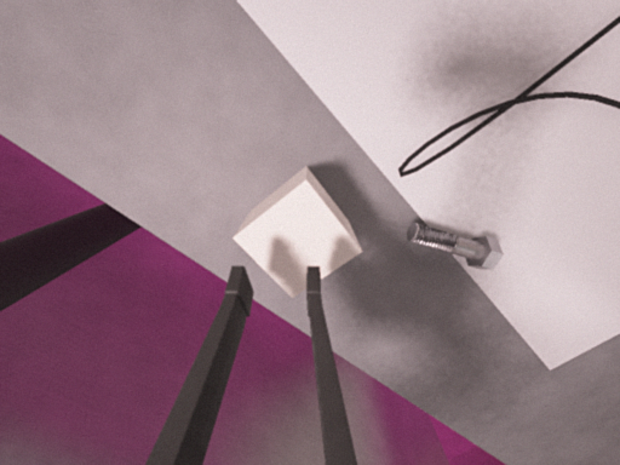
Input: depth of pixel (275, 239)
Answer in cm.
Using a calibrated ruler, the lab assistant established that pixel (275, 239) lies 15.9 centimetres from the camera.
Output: 15.9 centimetres.
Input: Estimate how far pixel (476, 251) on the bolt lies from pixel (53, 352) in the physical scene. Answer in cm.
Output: Roughly 46.6 centimetres.
